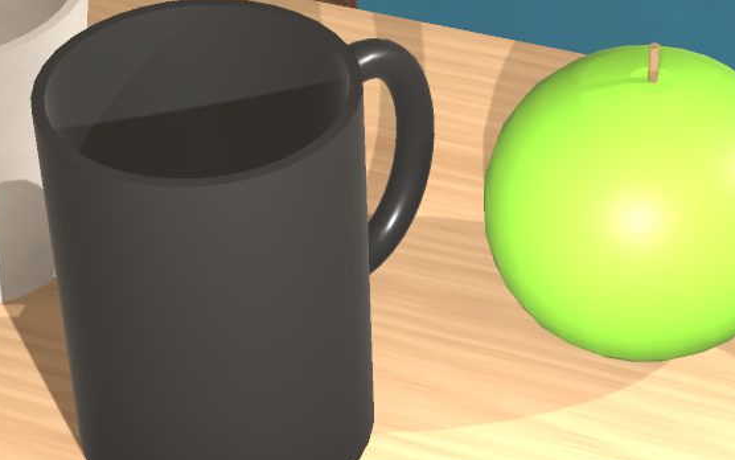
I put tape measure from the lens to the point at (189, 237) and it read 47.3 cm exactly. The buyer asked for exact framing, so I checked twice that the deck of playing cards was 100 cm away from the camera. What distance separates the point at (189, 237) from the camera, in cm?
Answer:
47.3 cm.
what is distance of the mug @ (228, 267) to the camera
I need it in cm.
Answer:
47.9 cm.
